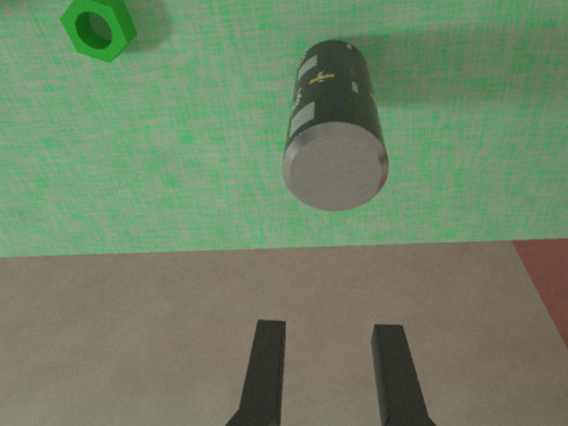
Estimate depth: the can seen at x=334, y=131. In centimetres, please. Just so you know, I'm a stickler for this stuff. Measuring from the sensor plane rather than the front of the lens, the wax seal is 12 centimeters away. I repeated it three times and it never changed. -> 18.3
